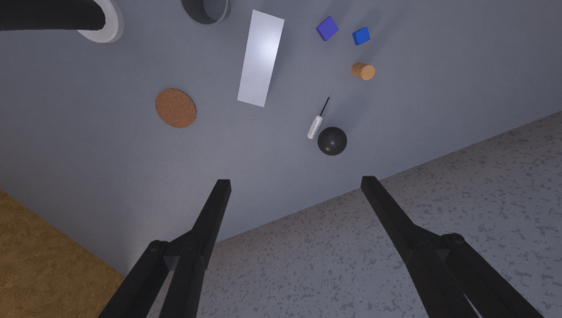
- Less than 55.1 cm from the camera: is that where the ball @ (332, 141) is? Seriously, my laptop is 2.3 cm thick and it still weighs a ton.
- yes
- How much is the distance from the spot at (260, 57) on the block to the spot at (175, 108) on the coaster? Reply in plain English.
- I get 24 cm.
